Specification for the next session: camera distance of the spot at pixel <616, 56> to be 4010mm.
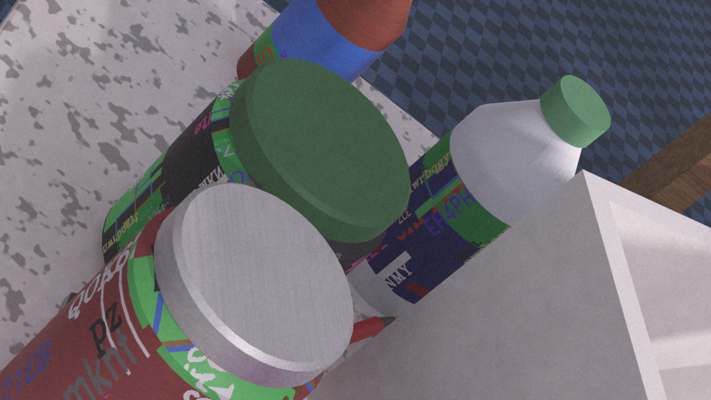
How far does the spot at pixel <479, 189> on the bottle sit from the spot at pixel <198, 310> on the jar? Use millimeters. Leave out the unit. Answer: 230
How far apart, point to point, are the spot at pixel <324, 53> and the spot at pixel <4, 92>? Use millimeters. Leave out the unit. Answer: 156
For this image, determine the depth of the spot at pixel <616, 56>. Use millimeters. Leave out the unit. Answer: 3276
